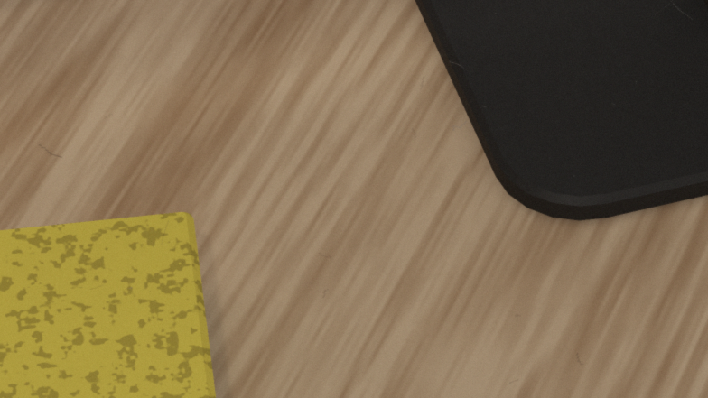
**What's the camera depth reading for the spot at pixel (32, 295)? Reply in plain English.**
Approximately 820 mm.

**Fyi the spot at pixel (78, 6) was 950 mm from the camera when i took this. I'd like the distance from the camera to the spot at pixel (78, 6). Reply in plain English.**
It's 950 mm away.

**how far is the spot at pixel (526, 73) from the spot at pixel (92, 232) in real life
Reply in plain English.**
Straight line: 153 mm.

